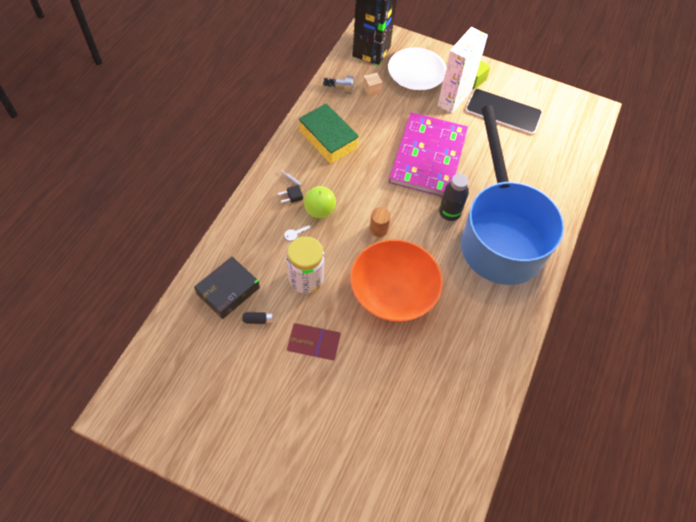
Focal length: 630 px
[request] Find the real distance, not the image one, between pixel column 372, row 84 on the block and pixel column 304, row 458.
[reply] 0.799 metres
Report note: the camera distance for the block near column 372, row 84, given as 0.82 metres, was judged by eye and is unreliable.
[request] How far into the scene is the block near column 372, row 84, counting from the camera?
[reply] 1.378 metres
